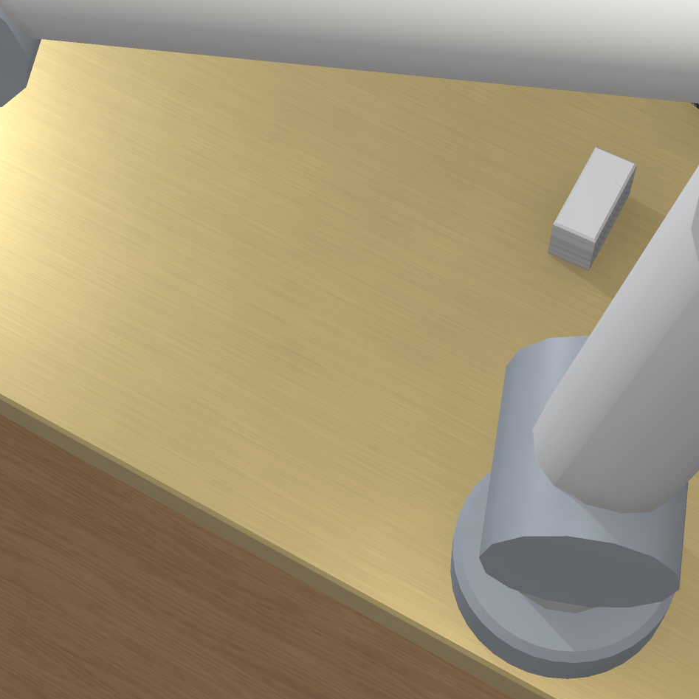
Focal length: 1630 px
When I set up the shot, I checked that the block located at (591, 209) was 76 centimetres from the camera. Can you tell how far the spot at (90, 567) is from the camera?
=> 141.6 centimetres.
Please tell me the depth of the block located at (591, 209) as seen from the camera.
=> 76 centimetres.
